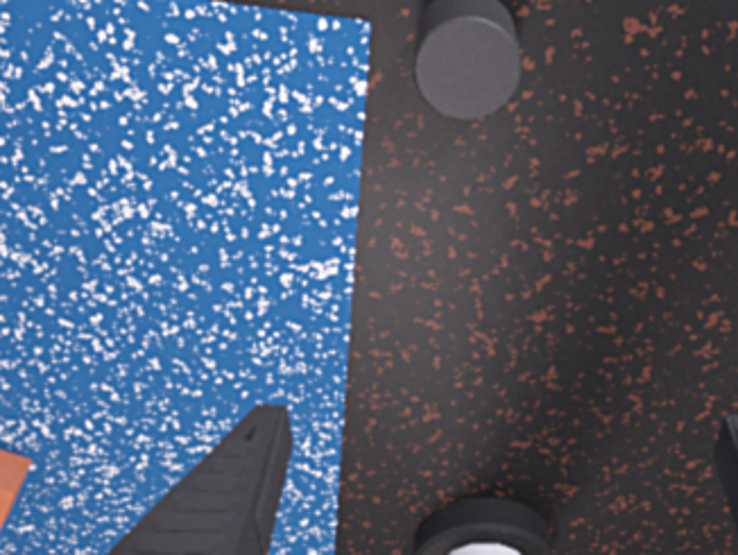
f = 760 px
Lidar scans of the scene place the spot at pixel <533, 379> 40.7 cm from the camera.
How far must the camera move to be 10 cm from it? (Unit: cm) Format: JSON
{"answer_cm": 30.7}
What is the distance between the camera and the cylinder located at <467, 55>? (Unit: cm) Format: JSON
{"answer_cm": 26.8}
